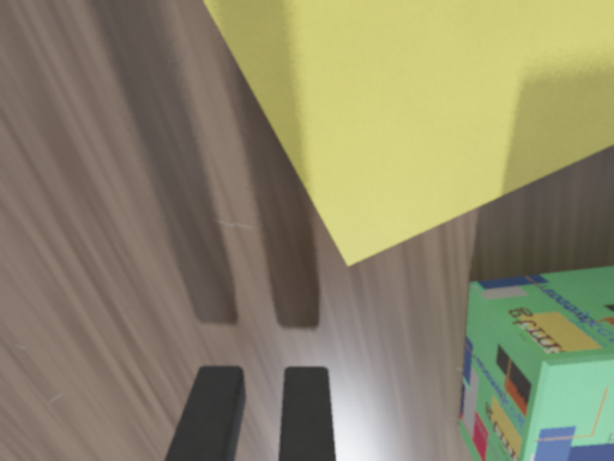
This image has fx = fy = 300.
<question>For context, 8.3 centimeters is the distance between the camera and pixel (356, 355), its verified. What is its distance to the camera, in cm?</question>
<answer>8.3 centimeters</answer>
